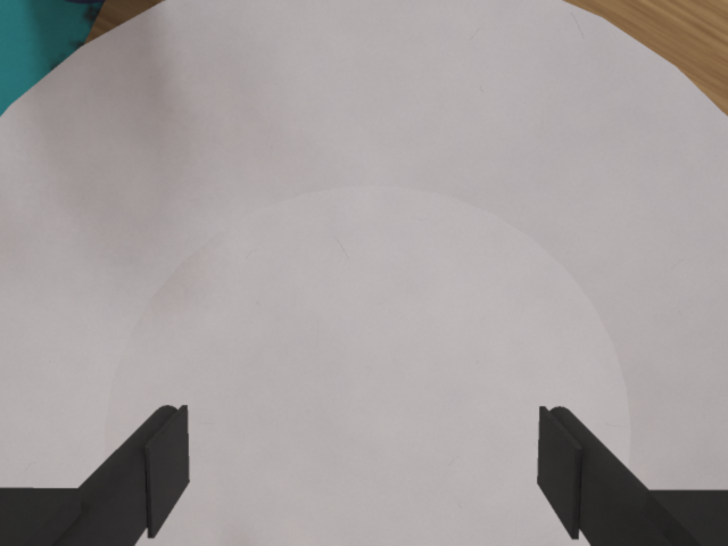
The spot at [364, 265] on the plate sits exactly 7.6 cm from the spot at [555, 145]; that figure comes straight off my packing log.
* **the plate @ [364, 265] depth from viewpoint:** 23 cm
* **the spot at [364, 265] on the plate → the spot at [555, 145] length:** 7.6 cm
